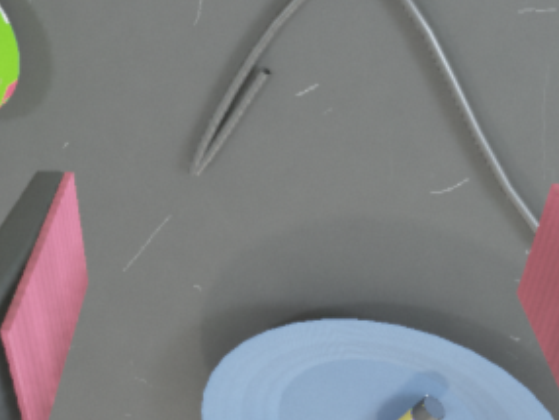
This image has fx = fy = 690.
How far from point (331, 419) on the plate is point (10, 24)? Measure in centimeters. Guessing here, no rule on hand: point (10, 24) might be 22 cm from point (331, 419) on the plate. 28.8 cm
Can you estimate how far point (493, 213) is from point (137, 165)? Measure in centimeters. 17.7 cm
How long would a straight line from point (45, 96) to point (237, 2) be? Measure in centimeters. 11.8 cm
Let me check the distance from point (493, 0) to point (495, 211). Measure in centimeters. 9.9 cm
